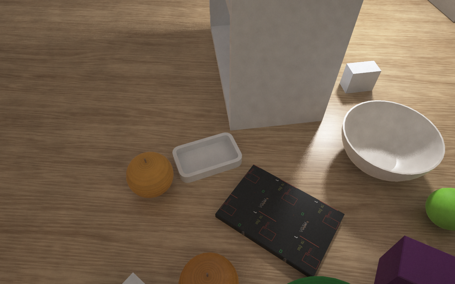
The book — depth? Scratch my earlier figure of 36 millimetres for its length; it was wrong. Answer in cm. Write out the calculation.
Actual size ≈ 18.0 cm
Edges: (231, 193), (328, 246)
Size in the image = sqrt((328 - 231)^2 + (246 - 193)^2) = 111 px
Focal length ≈ 320 px
Depth = focal length * actual size / size in the image = 320 * 18.0 / 111 = 51.9 cm
